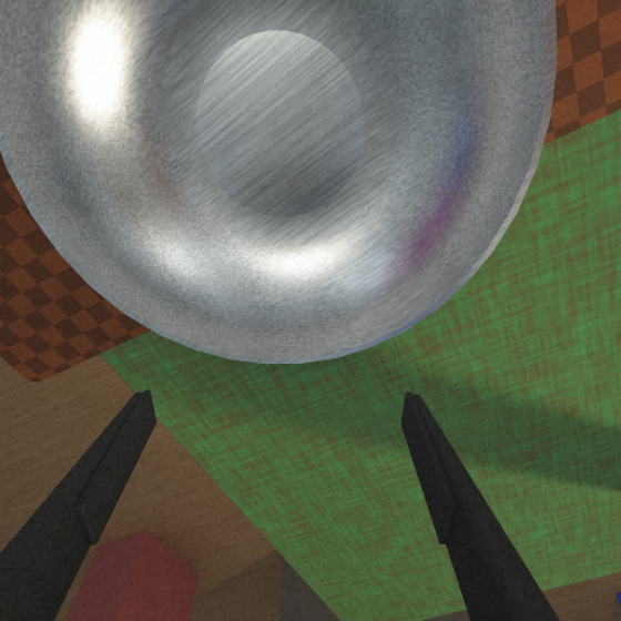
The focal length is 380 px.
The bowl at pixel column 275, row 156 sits 0.185 metres from the camera.
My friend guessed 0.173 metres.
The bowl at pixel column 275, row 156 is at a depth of 0.185 metres.
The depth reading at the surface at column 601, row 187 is 0.202 metres.
